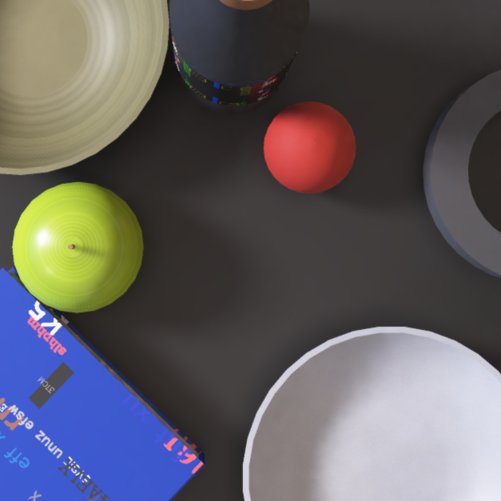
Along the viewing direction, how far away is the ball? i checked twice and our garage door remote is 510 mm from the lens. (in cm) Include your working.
True size ≈ 4.5 cm
Endpoints: (277, 115), (341, 179)
Size in pixels = √((341 − 277)² + (179 − 115)²) = 91 px
Focal length ≈ 1280 px
Depth = focal length × true size ÷ size in pixels = 1280 × 4.5 ÷ 91 = 63.3 cm
